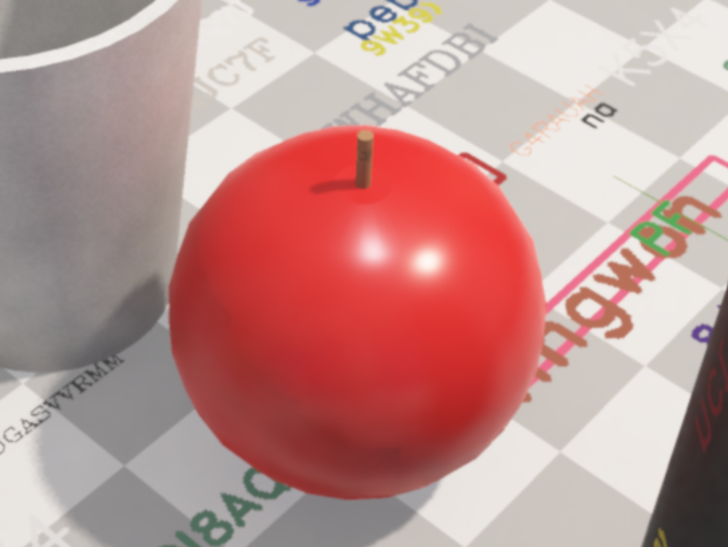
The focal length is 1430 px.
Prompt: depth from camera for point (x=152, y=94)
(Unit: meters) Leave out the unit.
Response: 0.234

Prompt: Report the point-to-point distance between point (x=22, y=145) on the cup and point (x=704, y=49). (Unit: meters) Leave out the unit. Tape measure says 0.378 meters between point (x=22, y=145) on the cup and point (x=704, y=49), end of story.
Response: 0.378

